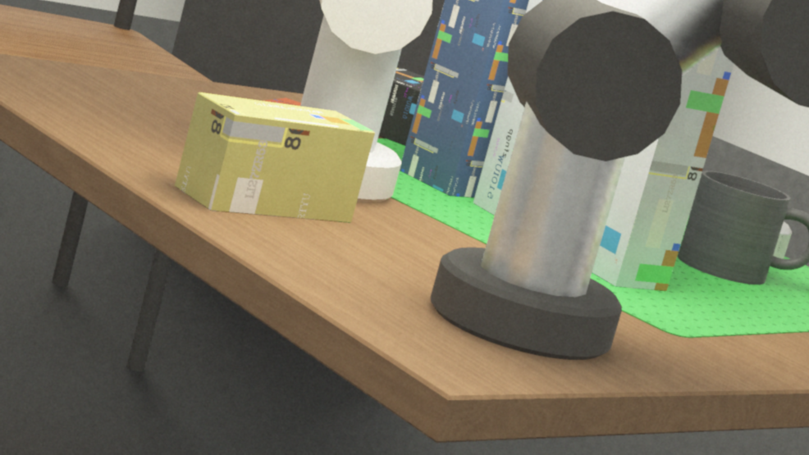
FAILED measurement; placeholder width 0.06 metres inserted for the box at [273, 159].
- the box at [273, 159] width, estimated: 0.08 metres.
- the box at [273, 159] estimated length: 0.13 metres.
